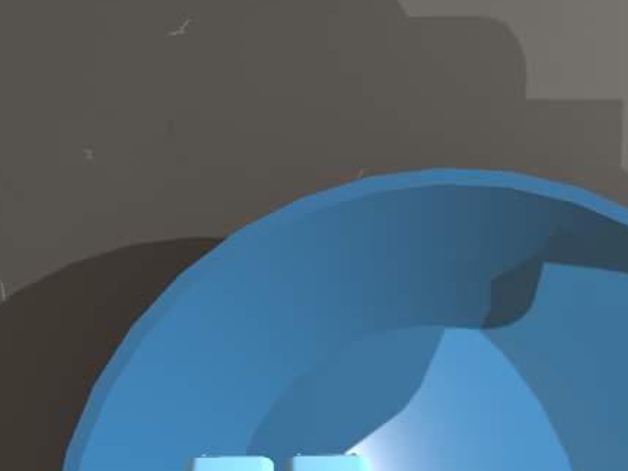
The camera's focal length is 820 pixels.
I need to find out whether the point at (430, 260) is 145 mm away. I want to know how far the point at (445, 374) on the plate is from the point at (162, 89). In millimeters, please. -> Around 86 mm.
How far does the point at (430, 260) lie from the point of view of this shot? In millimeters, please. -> Around 167 mm.
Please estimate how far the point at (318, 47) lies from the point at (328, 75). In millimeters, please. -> Around 6 mm.
